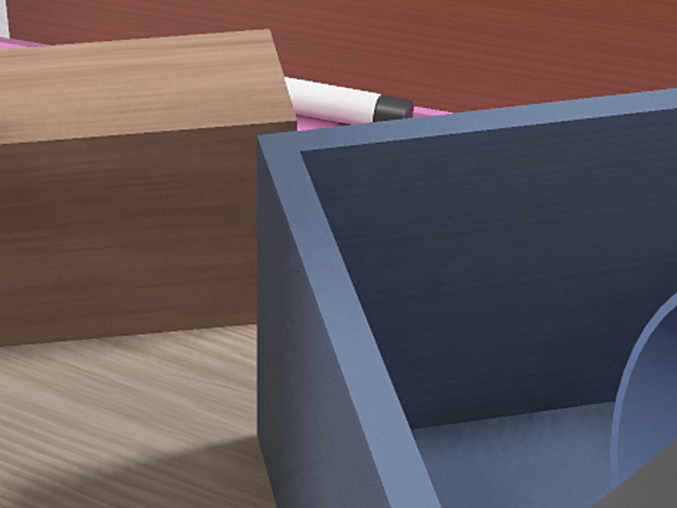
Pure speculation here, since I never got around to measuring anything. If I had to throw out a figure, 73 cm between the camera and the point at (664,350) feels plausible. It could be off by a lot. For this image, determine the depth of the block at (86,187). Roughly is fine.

47 cm

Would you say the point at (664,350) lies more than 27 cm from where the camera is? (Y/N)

Y

